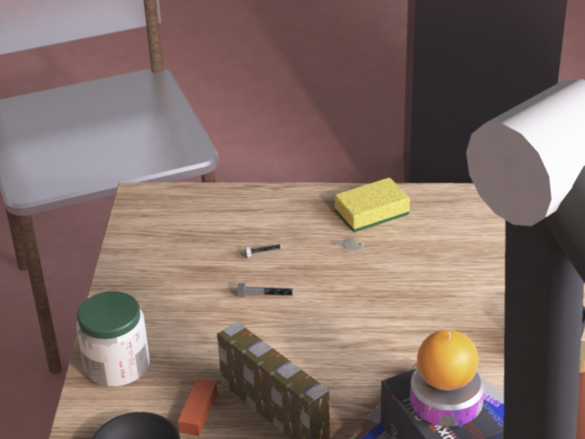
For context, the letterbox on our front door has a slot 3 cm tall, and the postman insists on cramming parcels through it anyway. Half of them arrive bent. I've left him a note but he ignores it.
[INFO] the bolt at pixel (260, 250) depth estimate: 184 cm.
